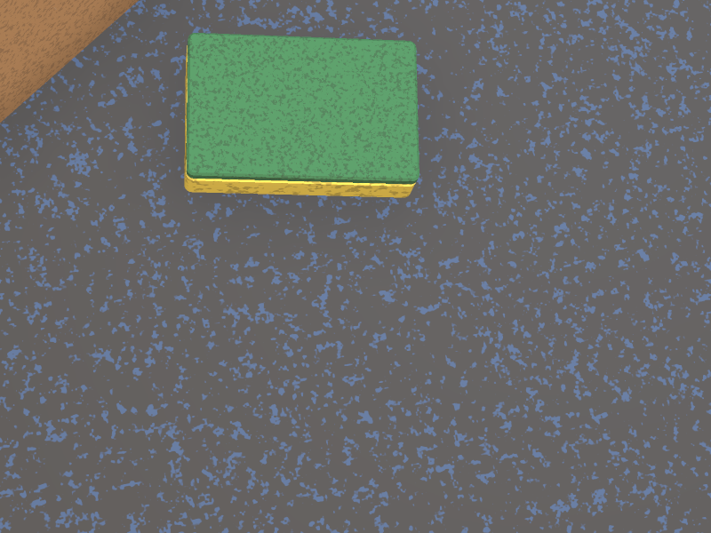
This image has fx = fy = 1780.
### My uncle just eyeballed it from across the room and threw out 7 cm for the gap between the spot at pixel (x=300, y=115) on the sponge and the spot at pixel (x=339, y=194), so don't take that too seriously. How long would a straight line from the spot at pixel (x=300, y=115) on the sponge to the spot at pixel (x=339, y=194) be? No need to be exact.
Roughly 4 cm

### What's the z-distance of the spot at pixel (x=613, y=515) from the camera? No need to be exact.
Roughly 75 cm

